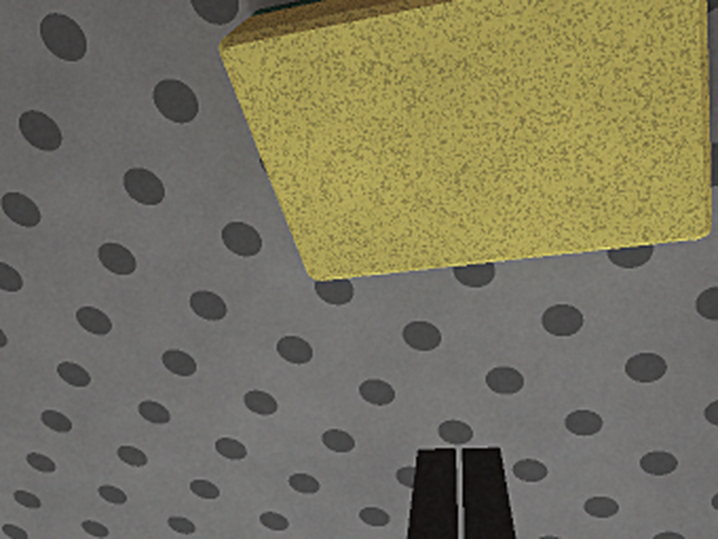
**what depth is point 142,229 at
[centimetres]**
25.5cm

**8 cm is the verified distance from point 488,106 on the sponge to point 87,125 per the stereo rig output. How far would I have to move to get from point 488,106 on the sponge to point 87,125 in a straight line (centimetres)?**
8cm

